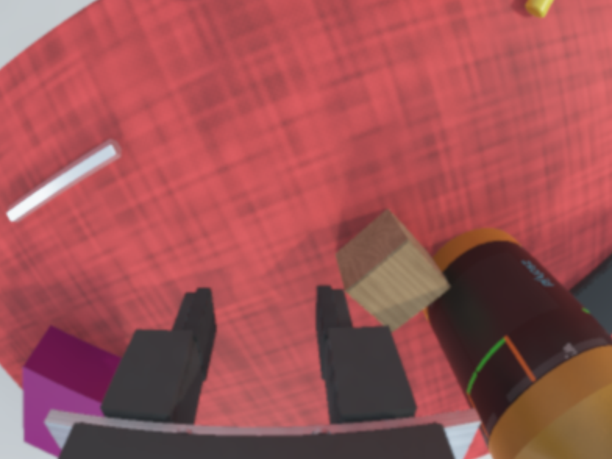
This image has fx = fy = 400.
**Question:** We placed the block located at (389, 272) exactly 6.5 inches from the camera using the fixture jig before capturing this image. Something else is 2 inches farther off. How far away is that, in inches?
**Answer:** Going by the figure you gave, it's 8.5 inches.

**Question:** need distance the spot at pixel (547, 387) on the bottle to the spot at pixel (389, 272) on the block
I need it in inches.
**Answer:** Straight line: 3.2 inches.

